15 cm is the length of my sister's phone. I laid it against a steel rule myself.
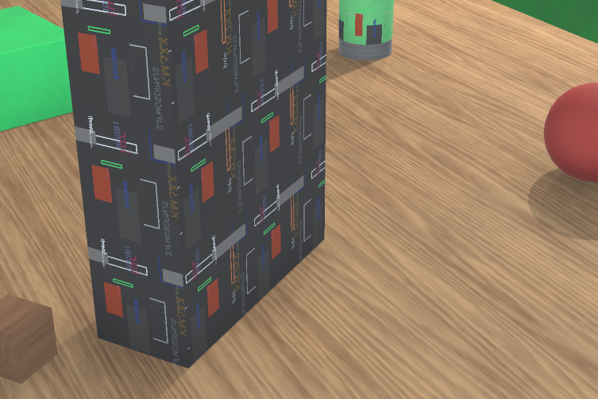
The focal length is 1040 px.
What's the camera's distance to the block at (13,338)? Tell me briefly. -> About 51.3 cm.
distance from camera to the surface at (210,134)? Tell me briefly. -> 50.5 cm or so.
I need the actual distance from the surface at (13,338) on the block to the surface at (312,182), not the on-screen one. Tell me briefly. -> The distance is about 20.1 cm.
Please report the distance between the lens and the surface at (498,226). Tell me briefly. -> Roughly 67.2 cm.
